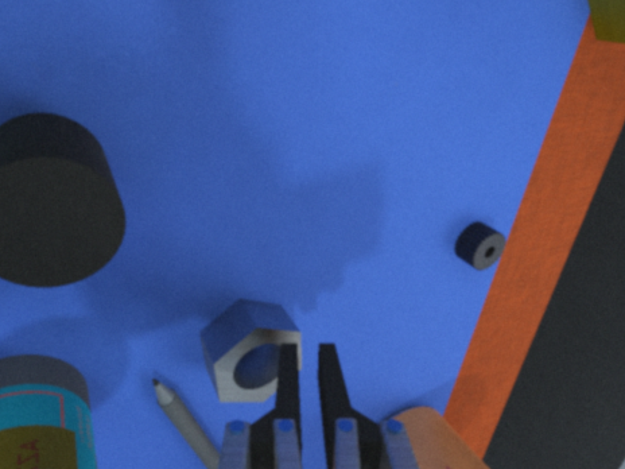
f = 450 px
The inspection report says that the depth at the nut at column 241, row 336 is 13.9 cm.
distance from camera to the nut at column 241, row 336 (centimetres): 13.9
